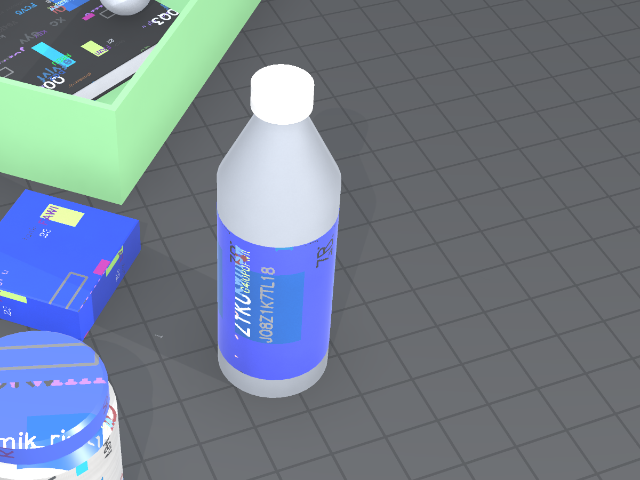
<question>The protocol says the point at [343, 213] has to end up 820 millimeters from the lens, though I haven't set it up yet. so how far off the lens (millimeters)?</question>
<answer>864 millimeters</answer>
